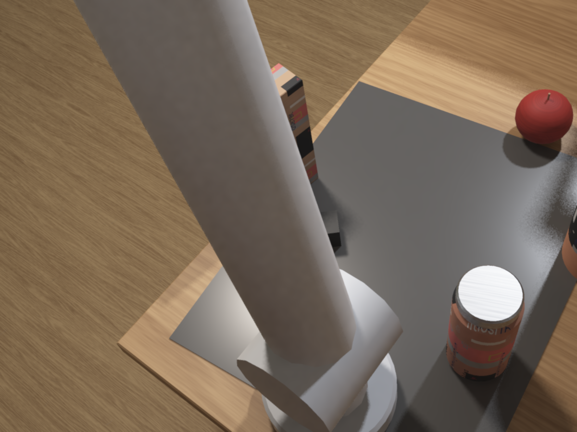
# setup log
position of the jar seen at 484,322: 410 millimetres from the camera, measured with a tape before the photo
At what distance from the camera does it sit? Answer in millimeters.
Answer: 410 millimetres from the camera.
